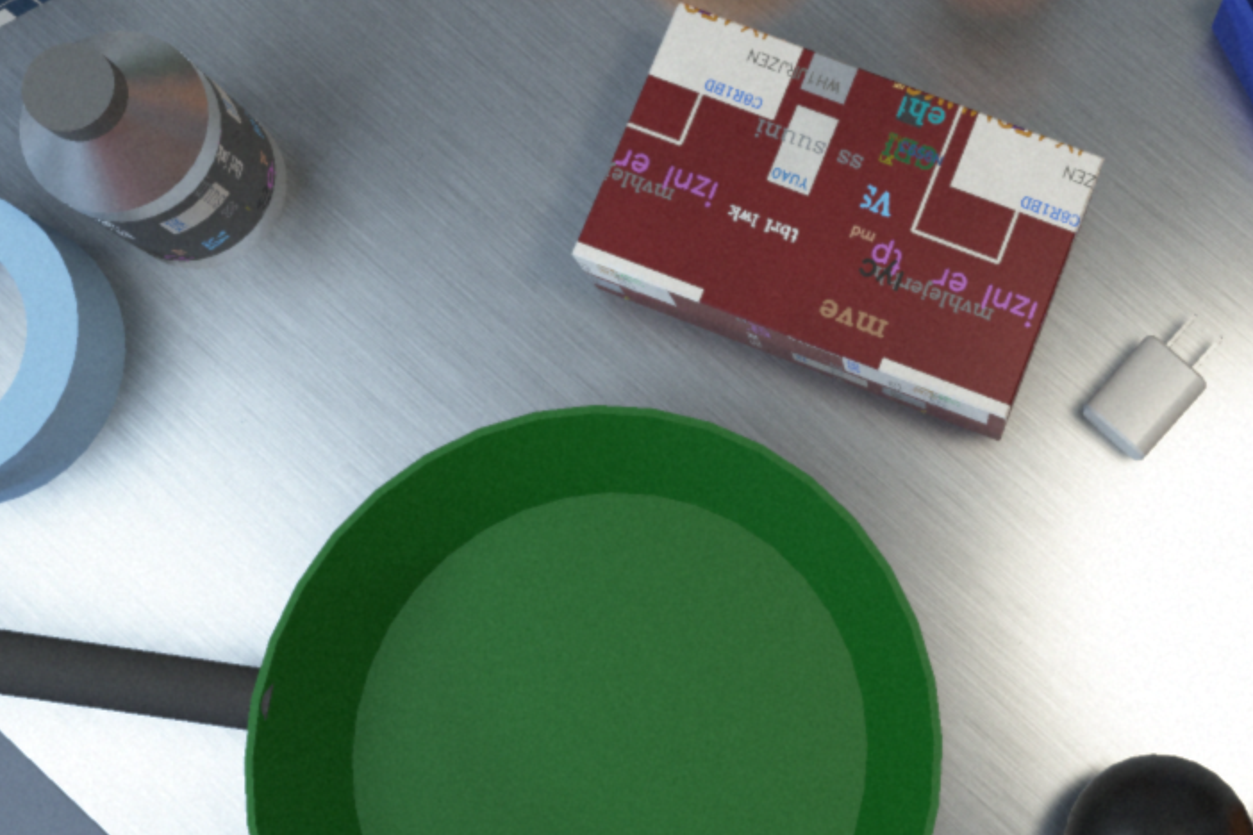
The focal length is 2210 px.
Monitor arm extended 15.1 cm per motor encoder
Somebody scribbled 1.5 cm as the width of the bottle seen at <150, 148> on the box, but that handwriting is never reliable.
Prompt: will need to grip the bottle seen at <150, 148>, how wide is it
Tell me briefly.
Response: Width-wise, the bottle seen at <150, 148> comes in at 6.2 cm.

